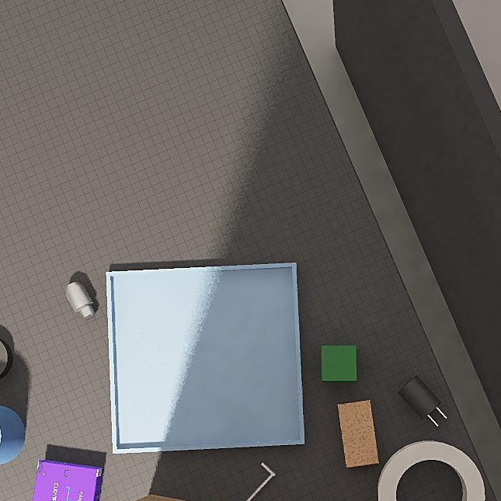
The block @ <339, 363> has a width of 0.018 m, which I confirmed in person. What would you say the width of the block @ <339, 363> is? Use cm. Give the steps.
True size ≈ 1.8 cm, as given
No estimate is needed, so the answer is 1.8 cm.
